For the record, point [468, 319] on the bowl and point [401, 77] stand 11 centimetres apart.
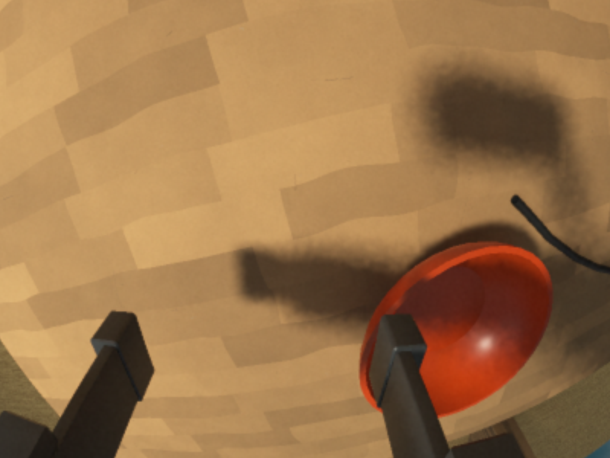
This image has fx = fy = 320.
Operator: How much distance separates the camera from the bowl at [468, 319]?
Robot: Depth: 13.3 centimetres.
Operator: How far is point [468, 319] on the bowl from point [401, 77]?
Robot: It's 11 centimetres.
